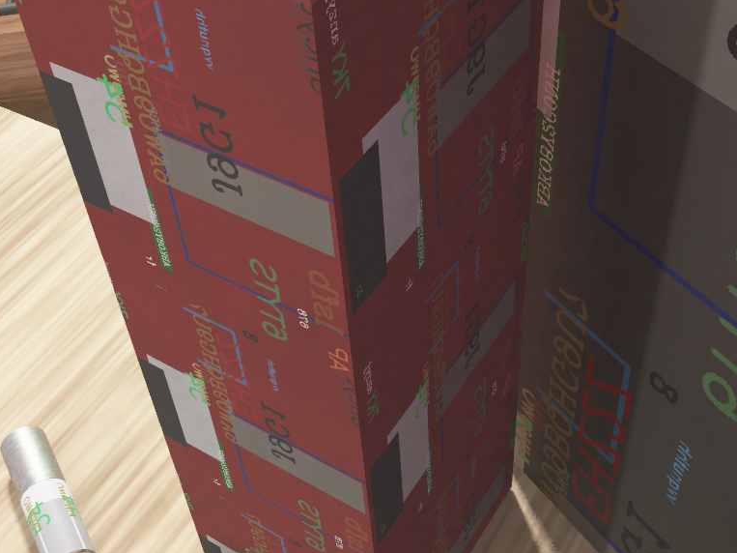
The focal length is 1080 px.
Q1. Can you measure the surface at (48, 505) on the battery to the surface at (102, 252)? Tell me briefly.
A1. 13.1 centimetres

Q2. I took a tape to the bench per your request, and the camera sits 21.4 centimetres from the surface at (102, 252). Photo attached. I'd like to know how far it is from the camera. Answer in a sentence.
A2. The camera is 21.4 centimetres from the surface at (102, 252).

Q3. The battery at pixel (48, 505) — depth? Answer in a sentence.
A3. The camera is 31.6 centimetres from the battery at pixel (48, 505).

